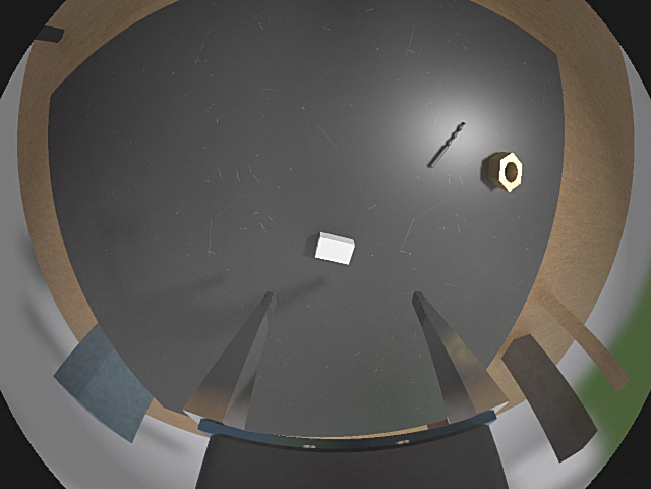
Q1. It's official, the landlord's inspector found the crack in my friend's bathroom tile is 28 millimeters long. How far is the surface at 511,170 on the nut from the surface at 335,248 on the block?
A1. roughly 228 millimeters

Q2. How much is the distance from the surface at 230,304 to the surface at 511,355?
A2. roughly 2653 millimeters

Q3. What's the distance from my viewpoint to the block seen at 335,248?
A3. roughly 215 millimeters

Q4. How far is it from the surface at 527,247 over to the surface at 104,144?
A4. roughly 619 millimeters

